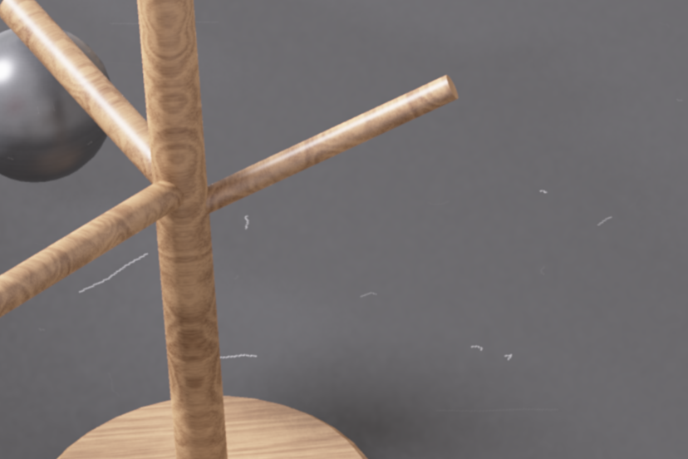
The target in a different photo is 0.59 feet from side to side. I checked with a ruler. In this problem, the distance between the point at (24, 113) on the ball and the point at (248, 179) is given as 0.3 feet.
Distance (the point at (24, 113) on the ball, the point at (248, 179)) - 0.3 feet
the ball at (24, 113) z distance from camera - 4.8 feet
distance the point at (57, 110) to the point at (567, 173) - 0.8 feet
